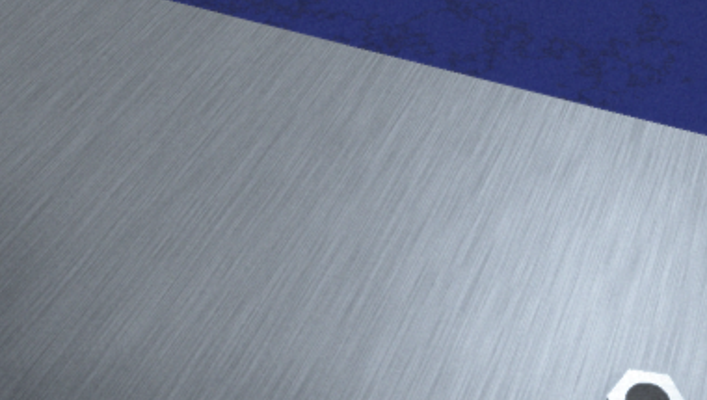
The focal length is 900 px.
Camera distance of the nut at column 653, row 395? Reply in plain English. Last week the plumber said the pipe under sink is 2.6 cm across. Estimated at 20.4 cm.
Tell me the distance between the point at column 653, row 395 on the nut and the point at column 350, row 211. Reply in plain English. Close to 9.8 cm.
